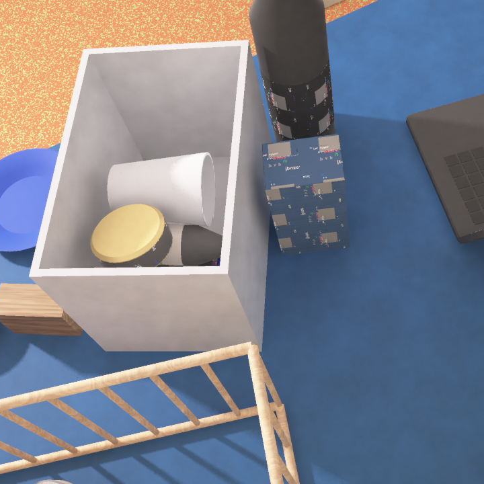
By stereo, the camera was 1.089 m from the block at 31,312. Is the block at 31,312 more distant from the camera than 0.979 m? yes
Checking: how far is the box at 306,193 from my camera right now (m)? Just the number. 1.013
